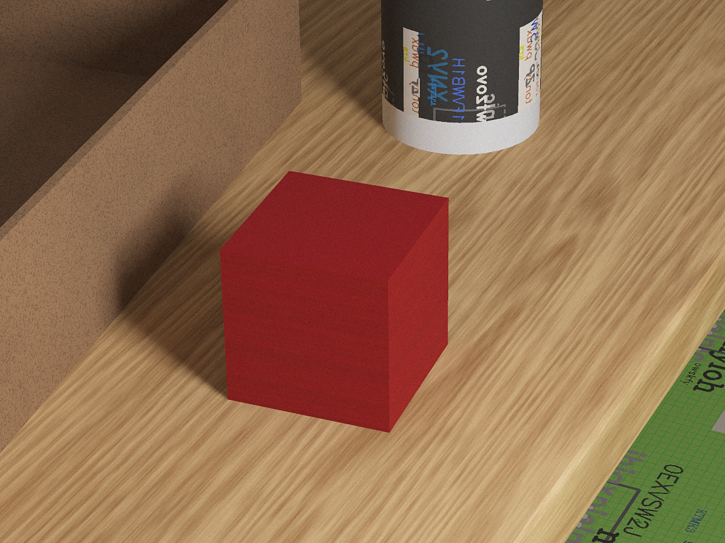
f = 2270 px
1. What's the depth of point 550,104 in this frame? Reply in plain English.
The camera sees point 550,104 at a depth of 997 mm.
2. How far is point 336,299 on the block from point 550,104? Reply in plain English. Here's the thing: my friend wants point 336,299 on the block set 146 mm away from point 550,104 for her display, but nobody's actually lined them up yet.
Measured point to point, point 336,299 on the block and point 550,104 are 268 mm apart.
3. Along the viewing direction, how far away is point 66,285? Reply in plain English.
Point 66,285 is at a depth of 800 mm.
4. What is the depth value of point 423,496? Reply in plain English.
The distance between the lens and point 423,496 is 746 mm.
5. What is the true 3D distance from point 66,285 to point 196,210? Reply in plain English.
The segment joining point 66,285 and point 196,210 has a length of 116 mm.
